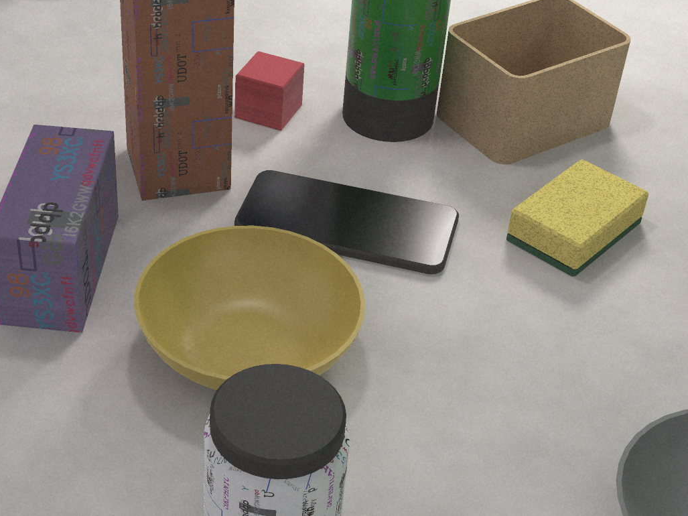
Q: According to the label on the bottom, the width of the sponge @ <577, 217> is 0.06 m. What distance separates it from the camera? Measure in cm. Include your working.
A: Real size = 6.0 cm (given)
Opposite edges: (549, 182), (605, 250)
Apparent size = √((605 - 549)² + (250 - 182)²) = 88 px
Focal length ≈ 1270 px
Depth = focal length × real size / apparent size = 1270 × 6.0 / 88 = 86.6 cm
